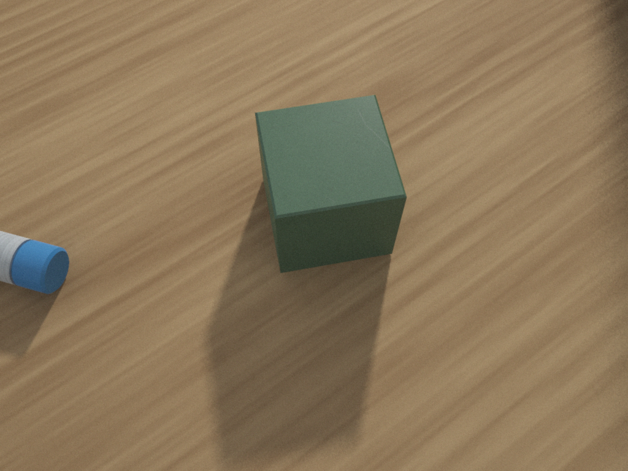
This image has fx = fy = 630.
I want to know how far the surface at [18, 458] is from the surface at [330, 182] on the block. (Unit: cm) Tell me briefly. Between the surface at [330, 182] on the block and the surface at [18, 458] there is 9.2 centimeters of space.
No need to estimate: it's 9.2 centimeters.
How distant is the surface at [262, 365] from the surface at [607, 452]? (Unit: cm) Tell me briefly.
8 centimeters
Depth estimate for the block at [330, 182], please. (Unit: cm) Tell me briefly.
13.8 centimeters.
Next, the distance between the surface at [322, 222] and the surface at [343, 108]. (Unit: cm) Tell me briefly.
2.8 centimeters
